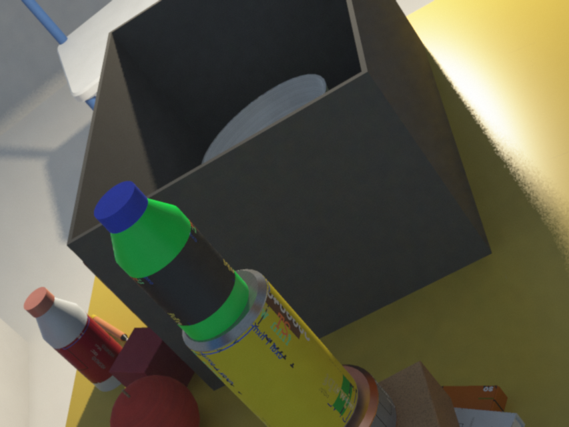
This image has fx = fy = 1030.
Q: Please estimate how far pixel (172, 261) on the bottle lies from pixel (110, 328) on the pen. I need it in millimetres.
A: 589
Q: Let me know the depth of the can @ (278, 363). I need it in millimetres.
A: 653
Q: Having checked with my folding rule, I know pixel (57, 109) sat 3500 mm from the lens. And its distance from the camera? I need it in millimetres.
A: 3500
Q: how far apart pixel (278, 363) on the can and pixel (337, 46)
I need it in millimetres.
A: 596
